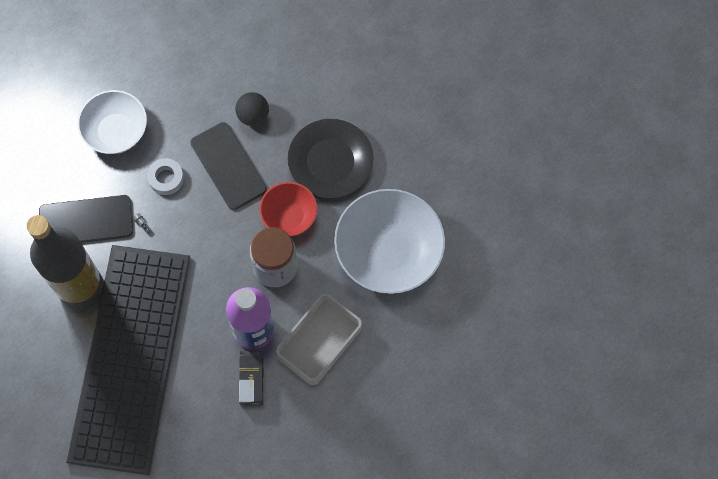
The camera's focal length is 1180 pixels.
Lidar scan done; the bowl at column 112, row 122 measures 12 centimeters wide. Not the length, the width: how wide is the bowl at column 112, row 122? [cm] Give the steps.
Real size = 12.0 cm (as stated)
There's nothing to calculate: the width is 12.0 cm.
